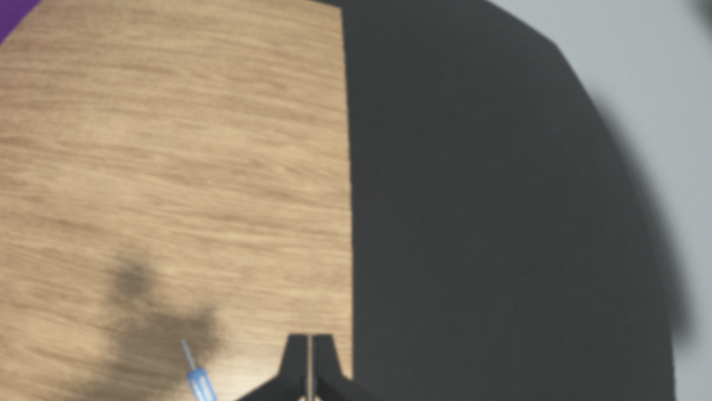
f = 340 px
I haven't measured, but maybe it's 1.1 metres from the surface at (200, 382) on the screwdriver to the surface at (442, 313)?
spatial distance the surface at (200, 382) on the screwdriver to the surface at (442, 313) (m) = 1.285
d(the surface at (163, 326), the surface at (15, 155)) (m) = 0.351
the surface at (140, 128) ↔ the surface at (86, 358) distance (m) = 0.33
